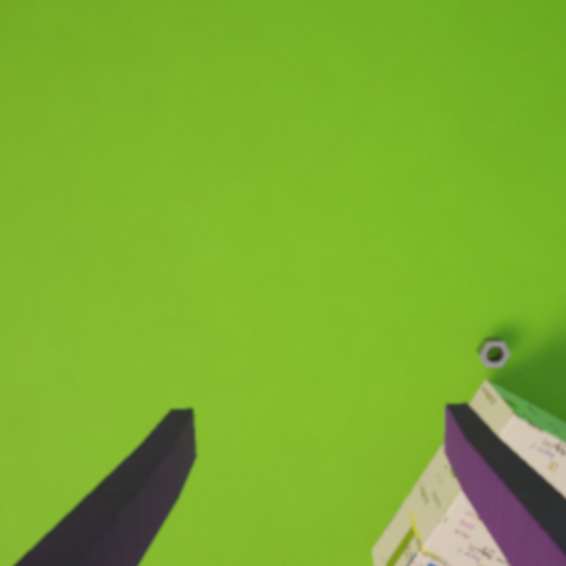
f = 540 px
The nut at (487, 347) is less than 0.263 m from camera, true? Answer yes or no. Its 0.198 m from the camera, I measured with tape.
yes
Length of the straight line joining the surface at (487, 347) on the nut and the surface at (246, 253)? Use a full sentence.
Measured in 3D, the distance from the surface at (487, 347) on the nut to the surface at (246, 253) is 0.097 m.
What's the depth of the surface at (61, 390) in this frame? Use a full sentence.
In camera coordinates, the surface at (61, 390) has a depth of 0.214 m.
